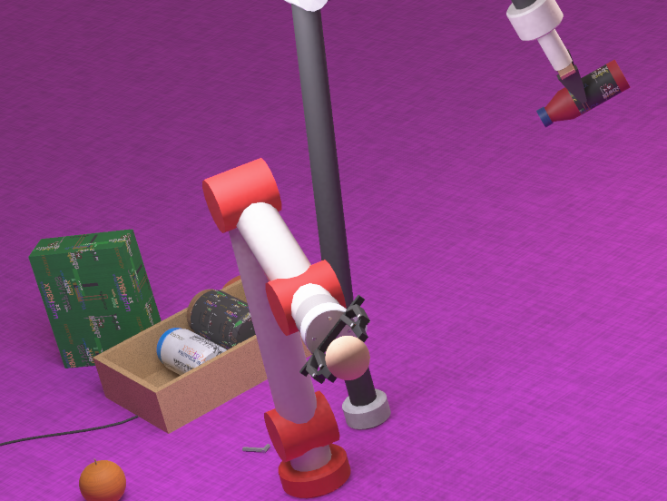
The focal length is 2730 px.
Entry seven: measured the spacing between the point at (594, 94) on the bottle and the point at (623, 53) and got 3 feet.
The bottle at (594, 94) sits 12 feet from the camera.
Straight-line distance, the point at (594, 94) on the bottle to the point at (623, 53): 3 feet.
